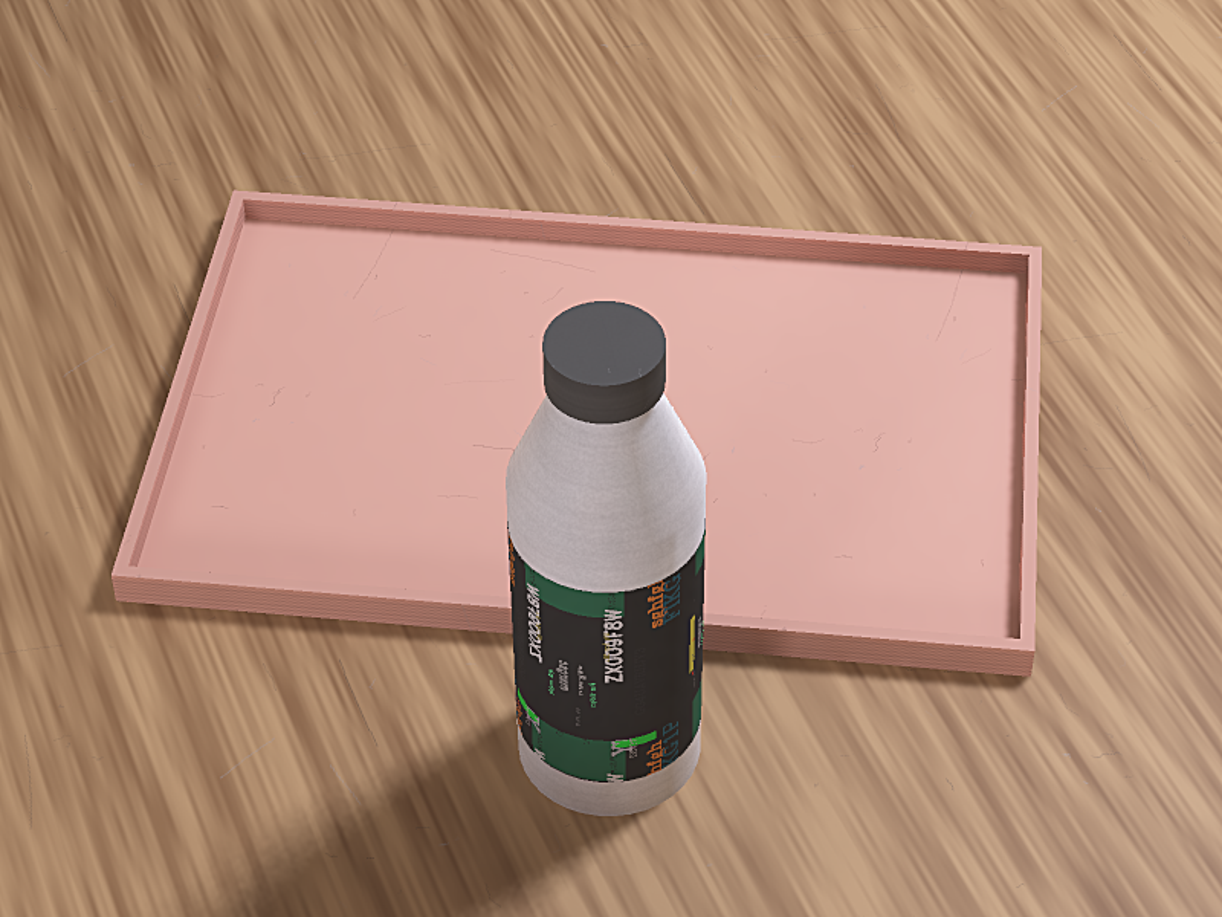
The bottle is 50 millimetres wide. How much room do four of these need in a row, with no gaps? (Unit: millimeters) 200 millimetres
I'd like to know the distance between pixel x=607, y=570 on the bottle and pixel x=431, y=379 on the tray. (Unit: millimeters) 205 millimetres
